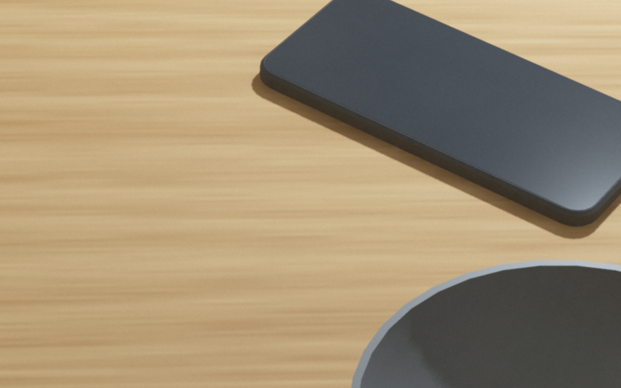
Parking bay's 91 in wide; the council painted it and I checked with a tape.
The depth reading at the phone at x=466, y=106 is 42 in.
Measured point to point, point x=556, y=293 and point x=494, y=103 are 6 in apart.
